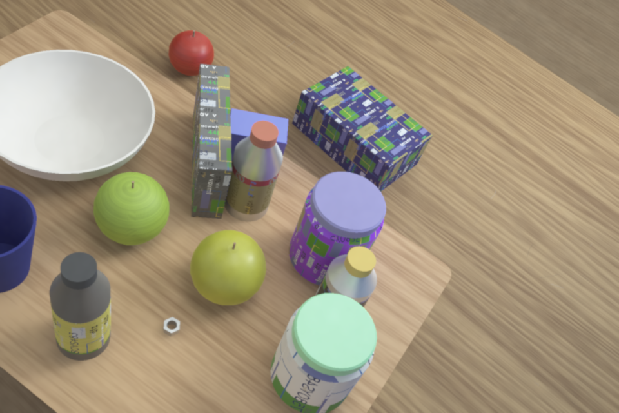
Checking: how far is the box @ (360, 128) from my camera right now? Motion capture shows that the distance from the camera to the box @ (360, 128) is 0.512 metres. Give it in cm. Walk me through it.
Distance from the camera = 51.2 cm, as given
No estimate is needed, so the answer is 51.2 cm.
